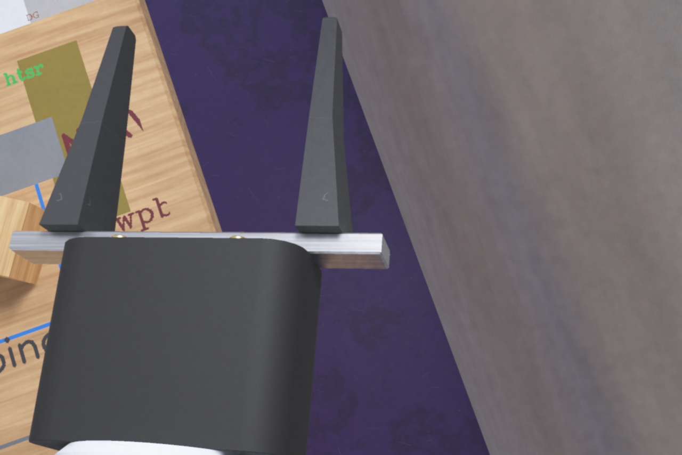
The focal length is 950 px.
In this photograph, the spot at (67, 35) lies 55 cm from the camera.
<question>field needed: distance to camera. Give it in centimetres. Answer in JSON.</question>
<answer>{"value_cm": 55}</answer>
